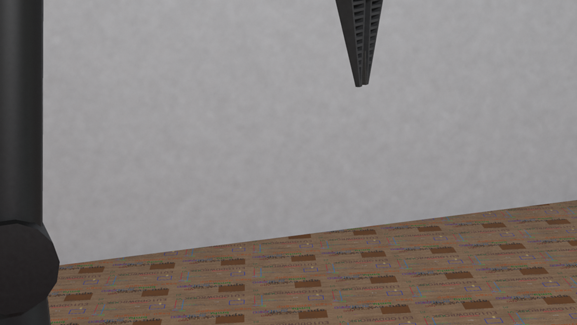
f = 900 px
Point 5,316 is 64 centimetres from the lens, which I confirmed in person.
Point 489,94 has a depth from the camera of 321.5 centimetres.
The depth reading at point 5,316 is 64 centimetres.
